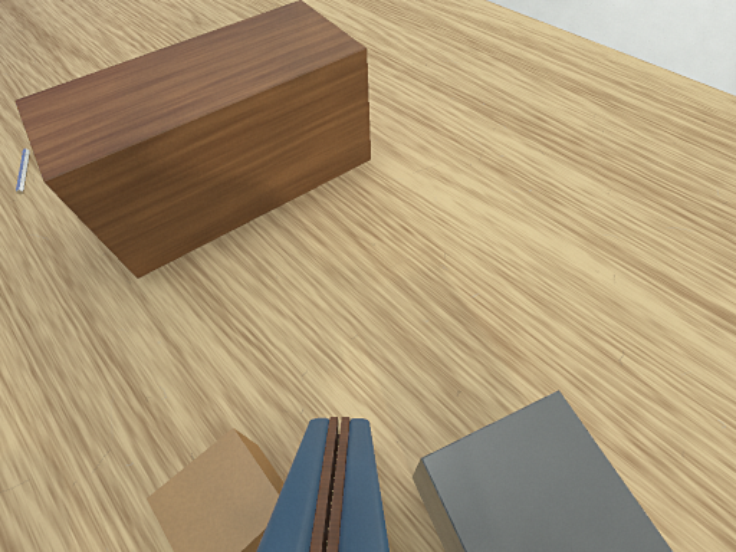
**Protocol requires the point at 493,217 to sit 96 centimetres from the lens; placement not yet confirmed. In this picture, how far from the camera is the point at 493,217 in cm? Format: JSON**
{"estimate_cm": 17.1}

